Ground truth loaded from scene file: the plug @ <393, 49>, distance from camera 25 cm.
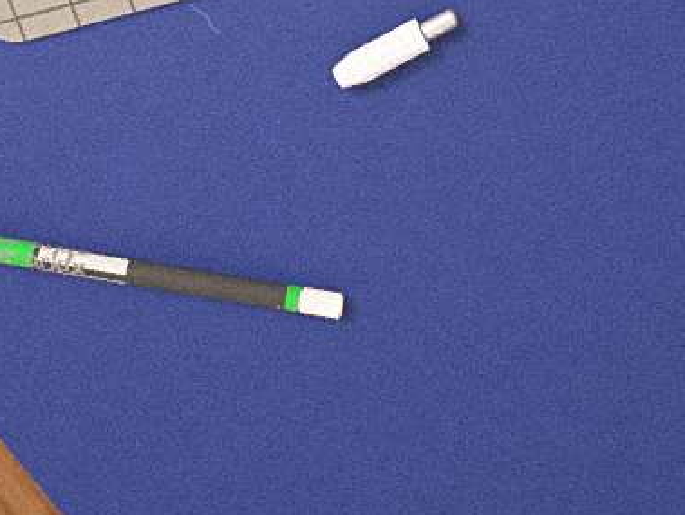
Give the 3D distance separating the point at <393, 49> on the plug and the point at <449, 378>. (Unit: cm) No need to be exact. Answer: Straight line: 11 cm.
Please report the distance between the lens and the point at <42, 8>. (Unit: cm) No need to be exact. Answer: 26 cm from the camera.
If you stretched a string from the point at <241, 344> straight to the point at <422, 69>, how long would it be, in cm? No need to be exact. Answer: I get 10 cm.
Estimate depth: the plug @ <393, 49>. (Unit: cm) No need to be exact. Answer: That's 25 cm.
